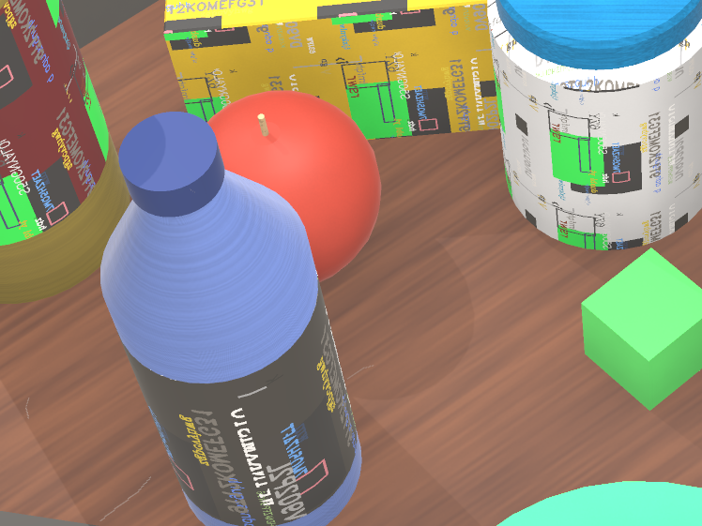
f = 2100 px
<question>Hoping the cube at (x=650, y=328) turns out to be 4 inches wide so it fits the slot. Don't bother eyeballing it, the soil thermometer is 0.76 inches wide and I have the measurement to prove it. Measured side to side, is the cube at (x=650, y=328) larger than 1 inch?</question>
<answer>Yes.</answer>
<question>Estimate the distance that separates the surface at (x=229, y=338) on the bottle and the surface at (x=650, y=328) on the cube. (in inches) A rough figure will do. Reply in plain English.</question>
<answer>Measured in 3D, the distance from the surface at (x=229, y=338) on the bottle to the surface at (x=650, y=328) on the cube is 7 inches.</answer>
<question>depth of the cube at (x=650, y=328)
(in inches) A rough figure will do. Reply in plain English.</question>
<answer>Seen from the camera, the cube at (x=650, y=328) lies at a depth of 29 inches.</answer>
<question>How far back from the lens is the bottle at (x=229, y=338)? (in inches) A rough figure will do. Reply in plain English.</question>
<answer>Relative to the camera, the bottle at (x=229, y=338) sits at a depth of 26 inches.</answer>
